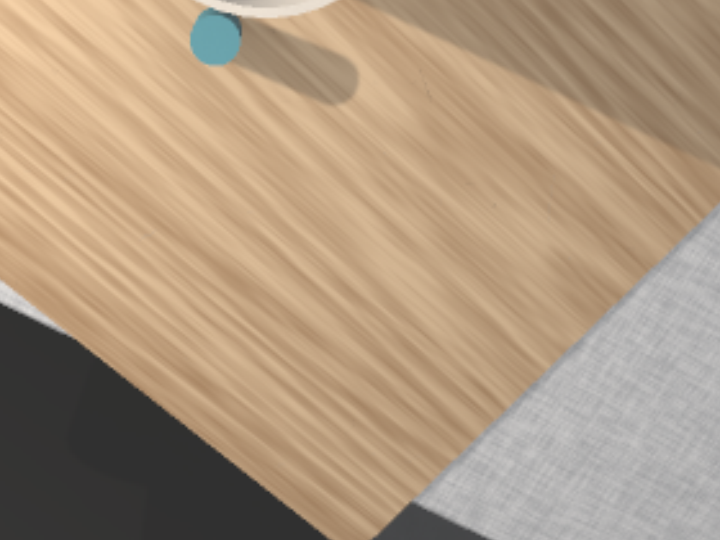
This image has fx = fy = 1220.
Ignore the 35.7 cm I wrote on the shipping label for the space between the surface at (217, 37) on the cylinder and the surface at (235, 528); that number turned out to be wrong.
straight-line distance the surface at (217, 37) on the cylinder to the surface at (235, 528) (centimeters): 72.2
